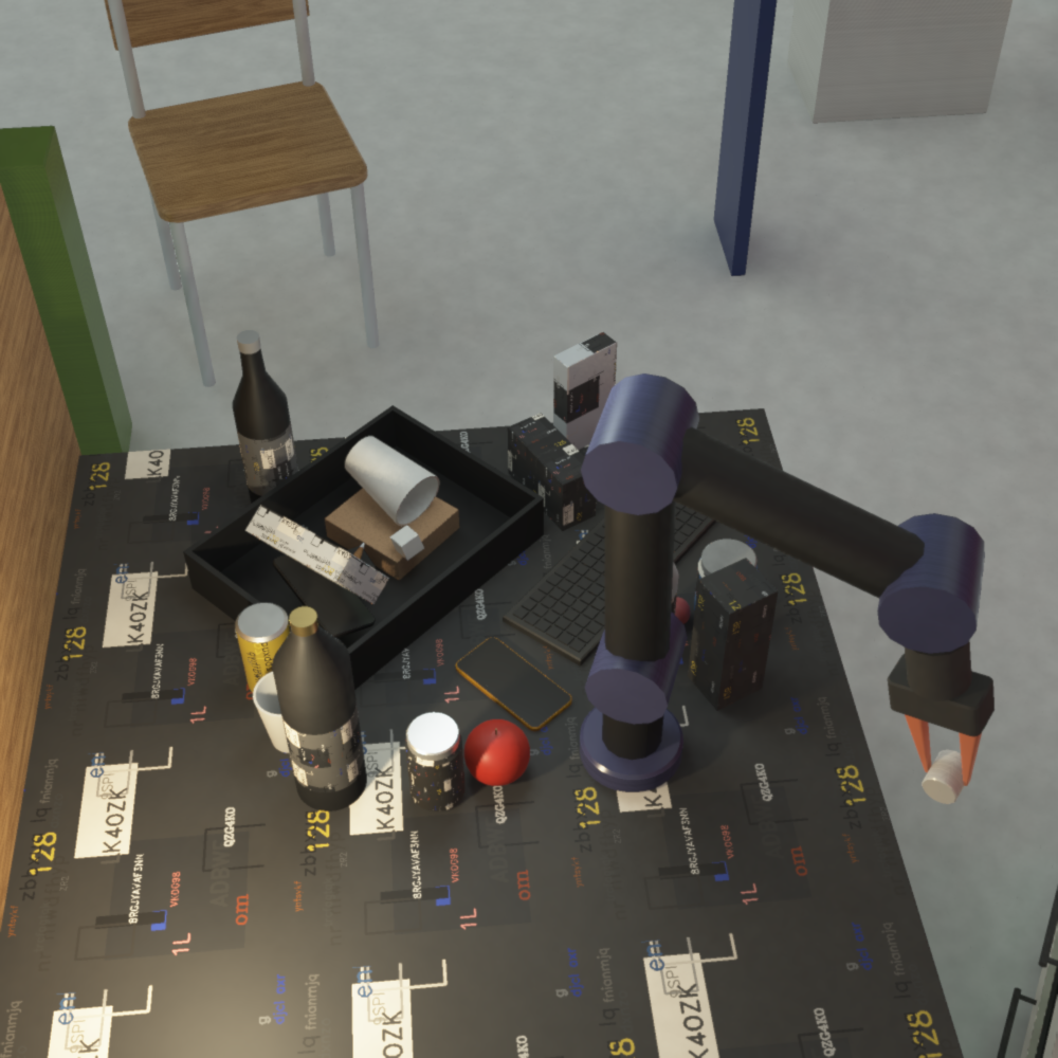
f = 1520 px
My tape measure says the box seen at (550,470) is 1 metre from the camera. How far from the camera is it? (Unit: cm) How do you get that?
Distance from the camera = 100.0 cm, as given
Answer: 100.0 cm
